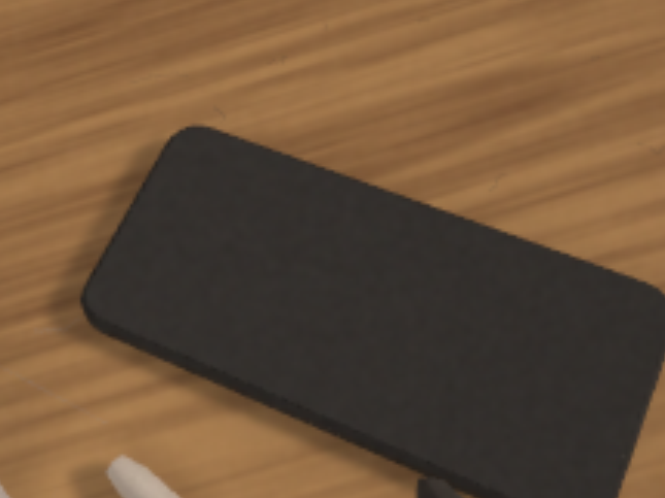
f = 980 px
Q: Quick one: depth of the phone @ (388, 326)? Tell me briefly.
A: It's 10.6 inches away.
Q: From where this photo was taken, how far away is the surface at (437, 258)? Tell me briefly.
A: Depth: 11 inches.
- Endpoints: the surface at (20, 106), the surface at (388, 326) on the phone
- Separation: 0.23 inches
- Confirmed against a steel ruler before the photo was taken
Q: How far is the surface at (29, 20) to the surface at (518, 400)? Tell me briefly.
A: Roughly 7.9 inches.
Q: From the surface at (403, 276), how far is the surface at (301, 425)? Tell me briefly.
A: It comes to 2 inches.
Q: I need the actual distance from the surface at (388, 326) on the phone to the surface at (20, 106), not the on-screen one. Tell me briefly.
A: 0.23 inches can't be right. It looks like about 5.5 inches.
